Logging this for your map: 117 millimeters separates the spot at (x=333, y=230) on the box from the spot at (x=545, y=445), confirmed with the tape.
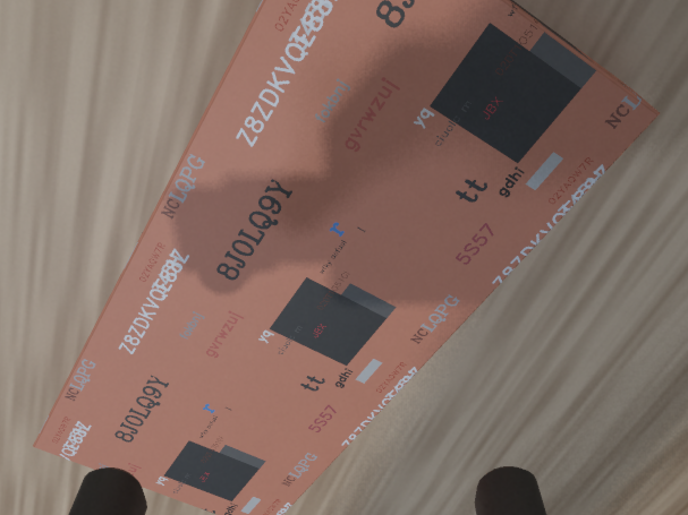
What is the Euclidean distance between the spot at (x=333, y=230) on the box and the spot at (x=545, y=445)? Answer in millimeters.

I'll go with the given 117 millimeters.

